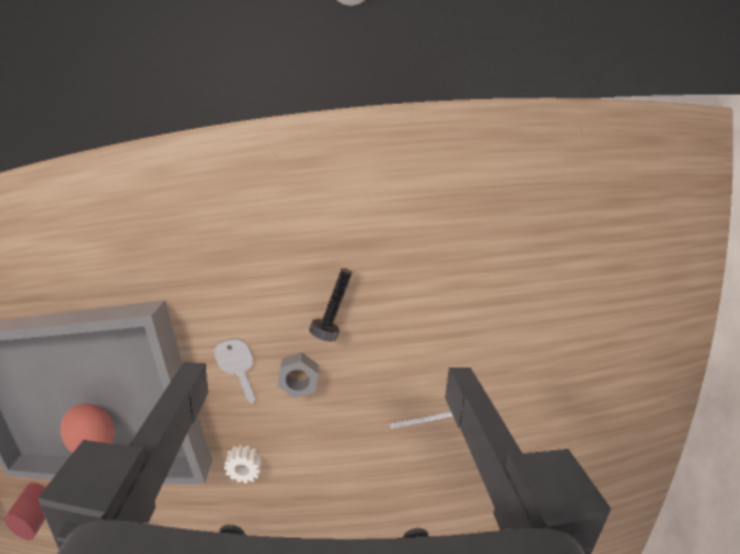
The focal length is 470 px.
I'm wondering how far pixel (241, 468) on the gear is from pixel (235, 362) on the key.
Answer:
0.095 m
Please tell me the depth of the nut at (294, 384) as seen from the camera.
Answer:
0.317 m
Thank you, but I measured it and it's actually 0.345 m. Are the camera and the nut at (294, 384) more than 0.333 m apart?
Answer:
yes
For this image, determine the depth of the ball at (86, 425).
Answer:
0.308 m
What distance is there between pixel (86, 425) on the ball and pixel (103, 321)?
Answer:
0.093 m
